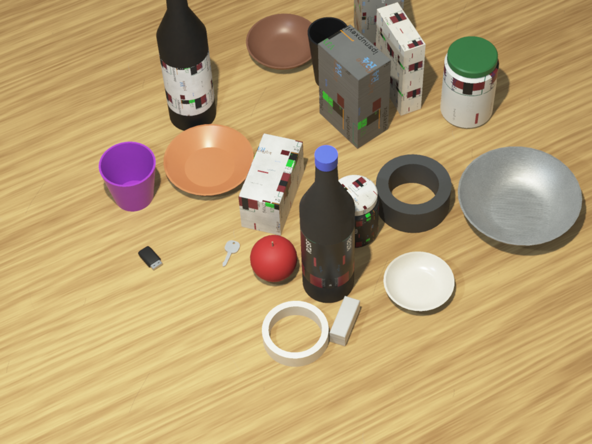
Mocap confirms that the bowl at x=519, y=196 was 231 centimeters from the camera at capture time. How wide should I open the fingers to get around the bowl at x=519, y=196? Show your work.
Distance = 231.0 cm (as stated)
Edge pixels: (458, 196), (581, 196)
Span in pixels = 581 - 458 = 123 px
Focal length ~ 1320 px
True span = distance * span in pixels / focal length = 231.0 * 123 / 1320 = 21.5 cm
